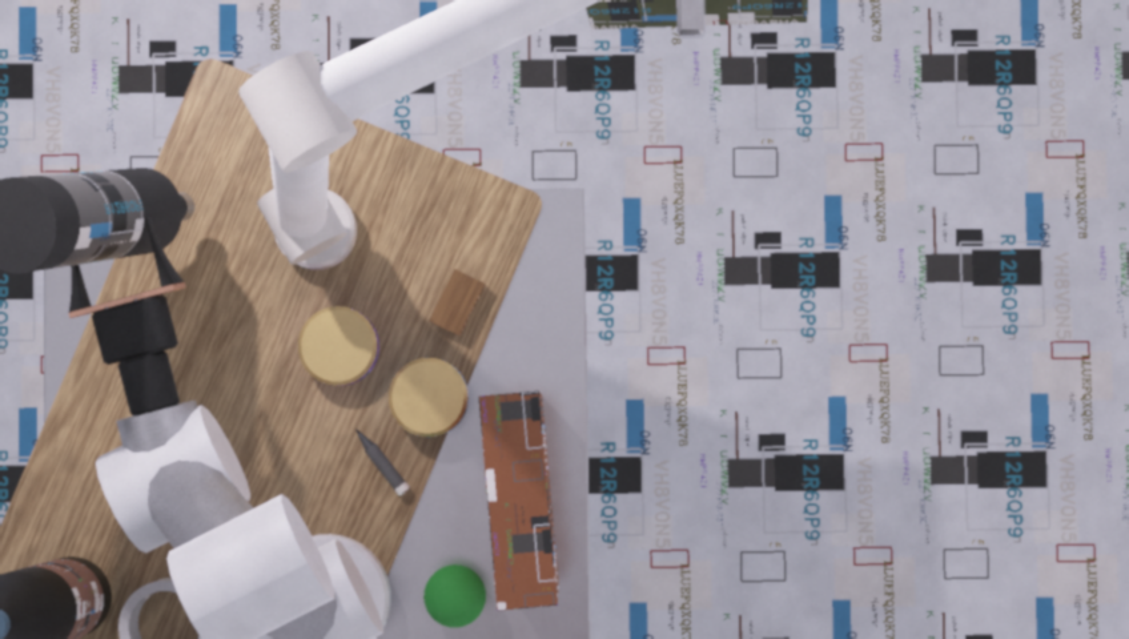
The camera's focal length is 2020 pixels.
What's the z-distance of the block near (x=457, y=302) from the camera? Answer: 7.1 feet.
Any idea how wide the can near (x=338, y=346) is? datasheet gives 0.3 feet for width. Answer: 0.3 feet.
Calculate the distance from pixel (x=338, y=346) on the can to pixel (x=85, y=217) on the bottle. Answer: 1.3 feet.
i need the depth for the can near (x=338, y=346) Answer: 7.6 feet.
